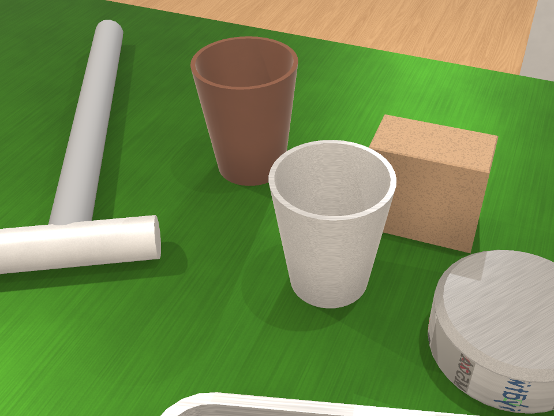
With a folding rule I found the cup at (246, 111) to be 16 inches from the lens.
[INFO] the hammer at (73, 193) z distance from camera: 16.4 inches
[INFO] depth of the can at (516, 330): 12.3 inches
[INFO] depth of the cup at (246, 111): 16 inches
